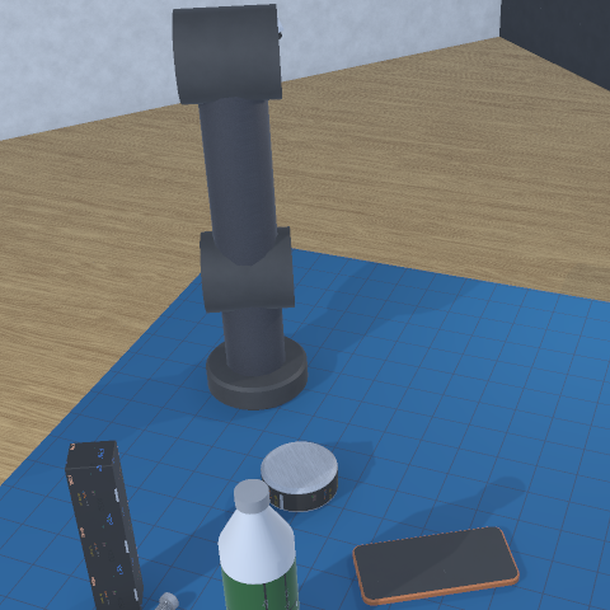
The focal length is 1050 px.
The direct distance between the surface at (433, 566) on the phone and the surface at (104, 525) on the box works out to 33.3 centimetres.
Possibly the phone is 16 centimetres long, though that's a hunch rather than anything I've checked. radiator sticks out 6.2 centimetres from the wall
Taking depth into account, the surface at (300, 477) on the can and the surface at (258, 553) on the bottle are 24.5 centimetres apart.
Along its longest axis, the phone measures 15.9 centimetres.
